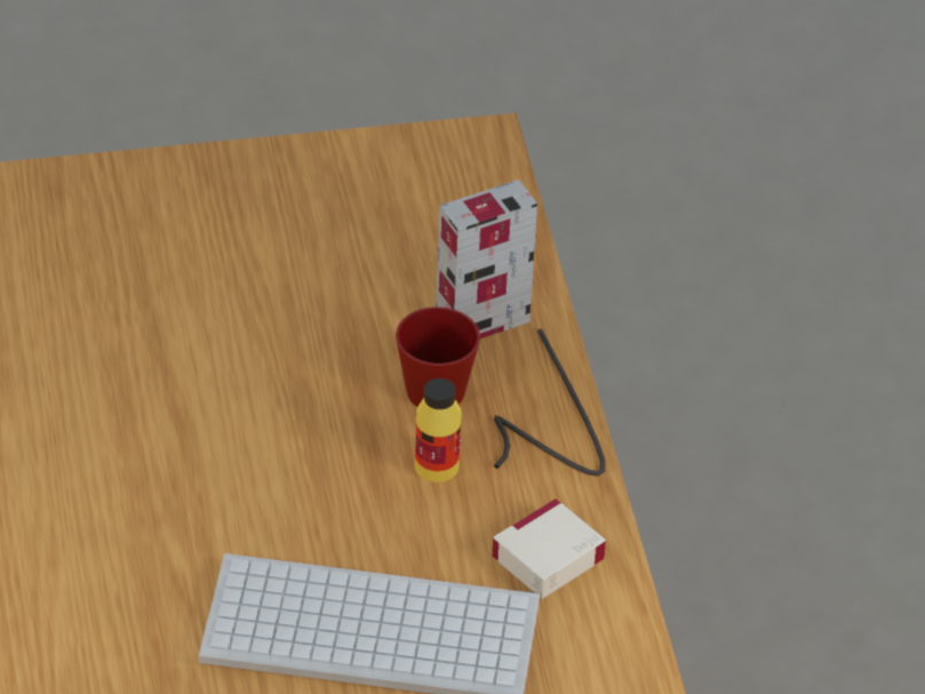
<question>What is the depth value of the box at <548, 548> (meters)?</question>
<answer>3.64 m</answer>
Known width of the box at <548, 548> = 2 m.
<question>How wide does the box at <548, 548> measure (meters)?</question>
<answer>I think there's been a mix-up: it looks like 0.09 m, not 2 m.</answer>
